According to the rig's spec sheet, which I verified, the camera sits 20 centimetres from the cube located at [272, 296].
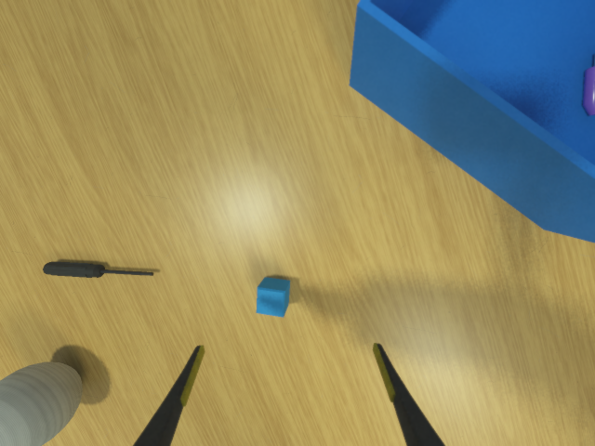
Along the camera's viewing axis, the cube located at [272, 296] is 20 centimetres out.
